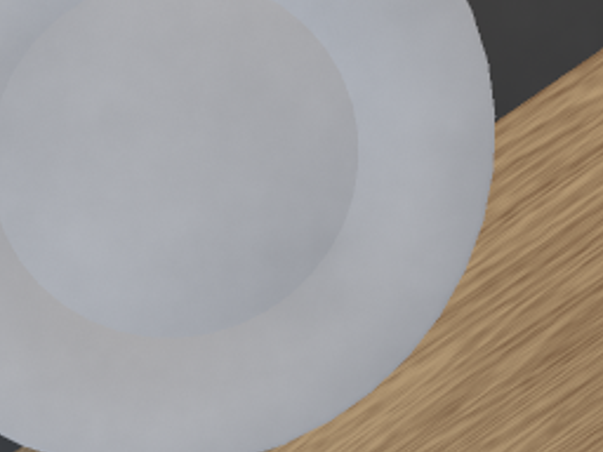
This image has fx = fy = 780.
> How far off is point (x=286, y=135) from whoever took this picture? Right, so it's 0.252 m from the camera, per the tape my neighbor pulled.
0.252 m
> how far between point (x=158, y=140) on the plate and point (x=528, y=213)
0.137 m
